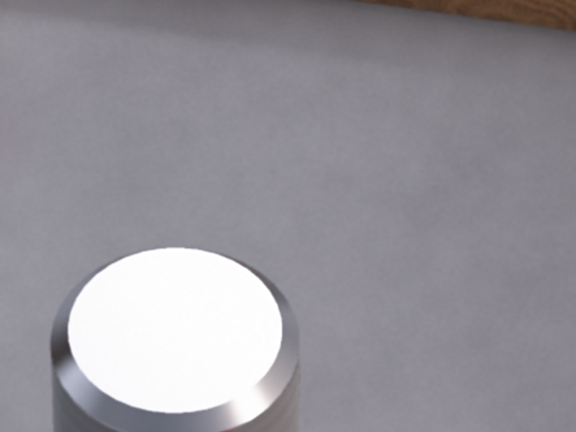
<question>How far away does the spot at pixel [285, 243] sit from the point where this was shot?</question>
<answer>1.44 metres</answer>
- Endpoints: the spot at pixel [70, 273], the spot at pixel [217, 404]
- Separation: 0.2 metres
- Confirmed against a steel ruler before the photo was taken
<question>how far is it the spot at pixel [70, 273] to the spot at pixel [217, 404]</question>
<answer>0.2 metres</answer>
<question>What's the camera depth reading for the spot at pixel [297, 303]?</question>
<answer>1.4 metres</answer>
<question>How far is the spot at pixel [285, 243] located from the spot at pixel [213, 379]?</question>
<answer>0.2 metres</answer>
